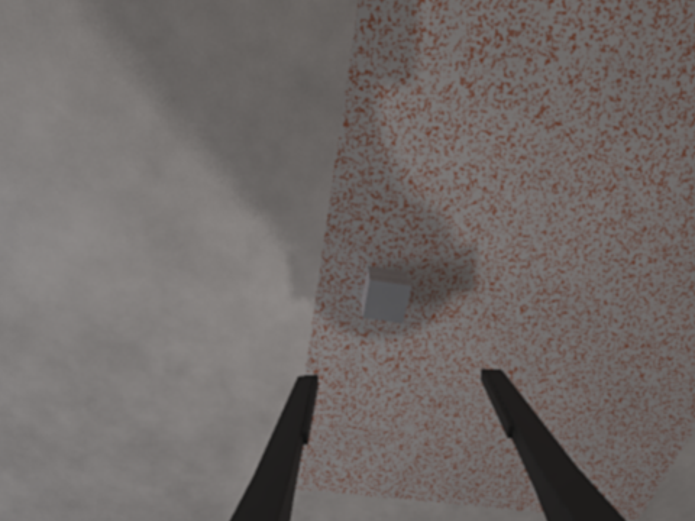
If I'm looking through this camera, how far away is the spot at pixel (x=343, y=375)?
About 266 mm.
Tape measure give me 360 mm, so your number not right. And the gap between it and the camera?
360 mm, as you mentioned.
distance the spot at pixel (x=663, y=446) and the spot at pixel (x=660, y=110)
Straight line: 361 mm.
